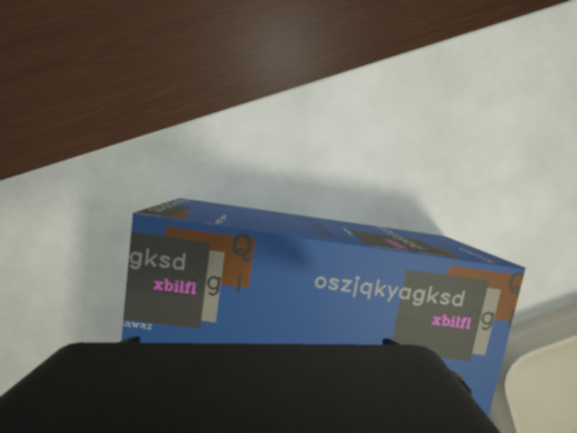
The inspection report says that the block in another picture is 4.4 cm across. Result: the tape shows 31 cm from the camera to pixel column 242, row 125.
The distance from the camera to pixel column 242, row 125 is 31 cm.
